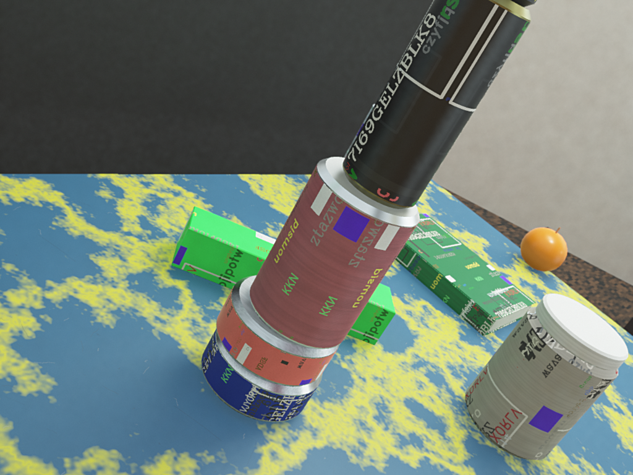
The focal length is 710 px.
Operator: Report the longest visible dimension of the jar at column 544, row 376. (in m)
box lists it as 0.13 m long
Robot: I'll go with the given 0.13 m.
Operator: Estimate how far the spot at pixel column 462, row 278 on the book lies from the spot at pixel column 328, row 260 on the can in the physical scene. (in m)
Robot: 0.38 m
